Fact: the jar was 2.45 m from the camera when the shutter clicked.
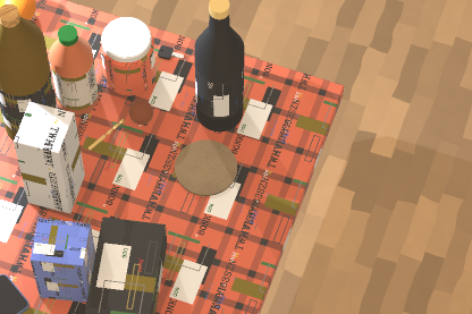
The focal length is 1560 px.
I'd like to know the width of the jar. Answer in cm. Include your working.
Depth = 245.0 cm (as stated)
Endpoints: (102, 58), (154, 53)
Span in pixels = √((154 - 102)² + (58 - 53)²) = 52 px
Physical span = depth · span in pixels / focal length = 245.0 · 52 / 1560 = 8.2 cm
